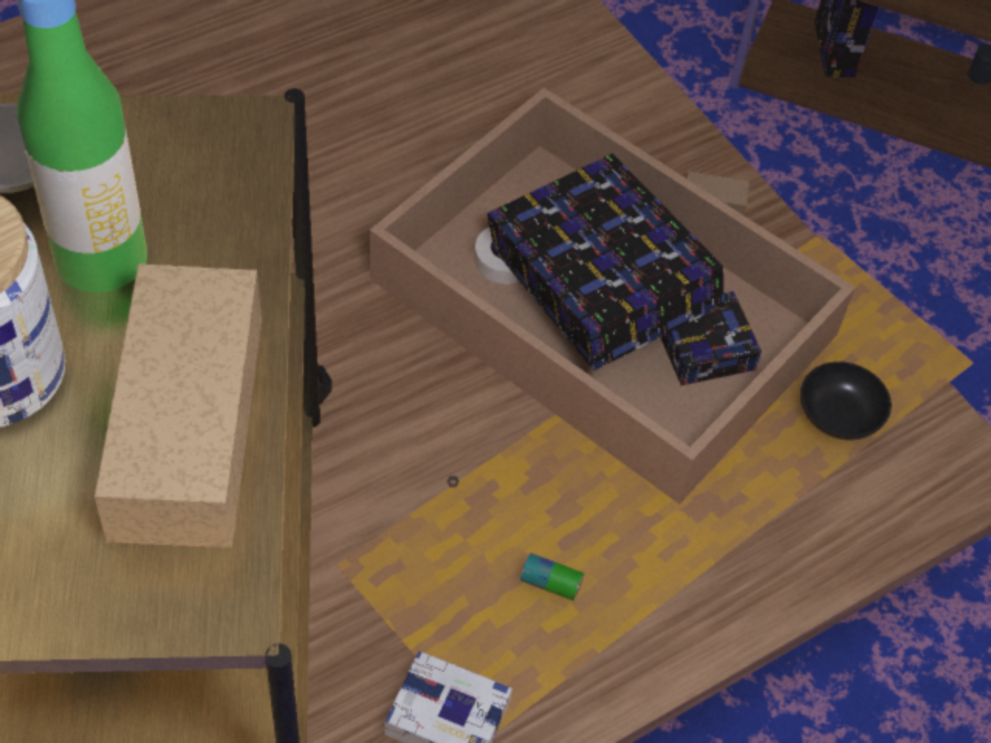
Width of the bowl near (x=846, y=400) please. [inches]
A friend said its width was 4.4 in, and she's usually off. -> 3.2 in
